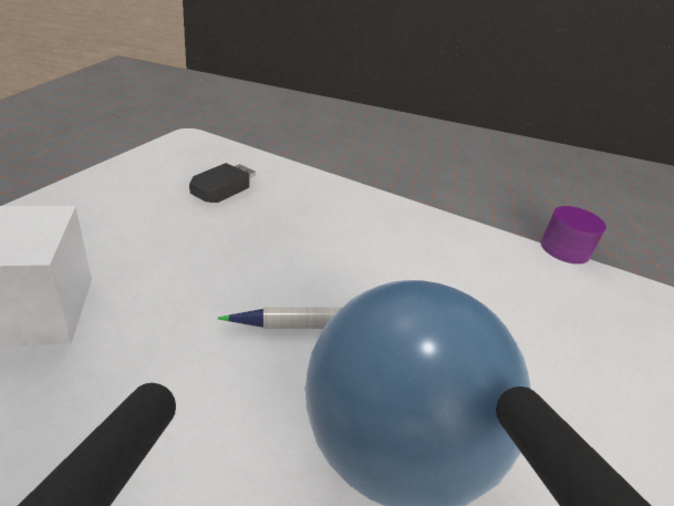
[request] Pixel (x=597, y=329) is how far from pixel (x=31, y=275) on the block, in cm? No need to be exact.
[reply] 24 cm.
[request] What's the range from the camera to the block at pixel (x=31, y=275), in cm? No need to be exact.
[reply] 17 cm.
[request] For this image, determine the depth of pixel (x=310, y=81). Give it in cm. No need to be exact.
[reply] 62 cm.
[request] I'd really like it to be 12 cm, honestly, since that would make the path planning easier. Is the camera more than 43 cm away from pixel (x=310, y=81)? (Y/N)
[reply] Y.
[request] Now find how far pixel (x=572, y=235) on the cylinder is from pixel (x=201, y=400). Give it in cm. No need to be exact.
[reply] 21 cm.
